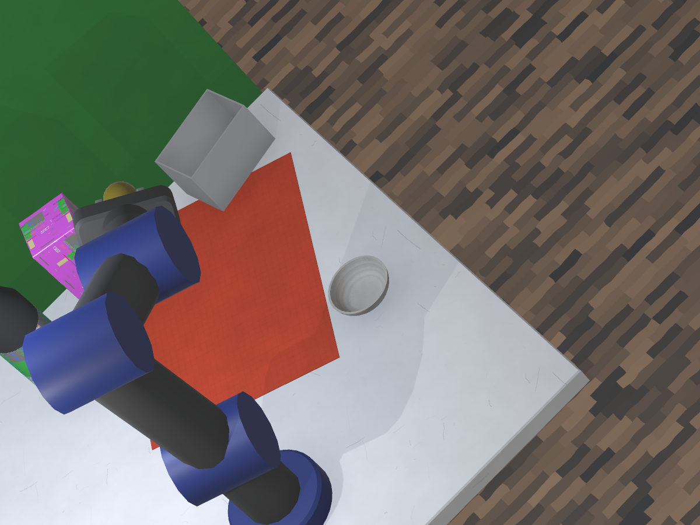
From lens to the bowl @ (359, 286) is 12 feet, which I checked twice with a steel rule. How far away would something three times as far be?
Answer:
36 feet
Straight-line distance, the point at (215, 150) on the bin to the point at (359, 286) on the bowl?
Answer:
~0.9 feet
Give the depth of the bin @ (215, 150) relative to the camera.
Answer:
~12.4 feet
